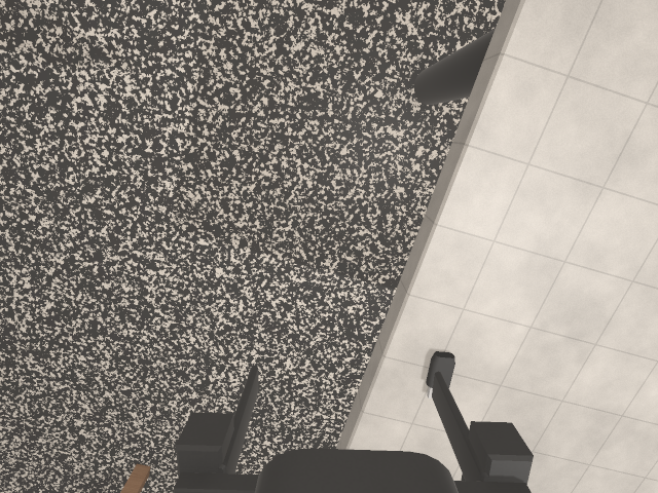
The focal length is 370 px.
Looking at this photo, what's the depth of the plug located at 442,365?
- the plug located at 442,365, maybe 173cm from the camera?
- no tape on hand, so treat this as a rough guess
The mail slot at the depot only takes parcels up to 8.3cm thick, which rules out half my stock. 28.6cm
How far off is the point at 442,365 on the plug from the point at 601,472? 20.2cm
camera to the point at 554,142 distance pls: 24.5cm
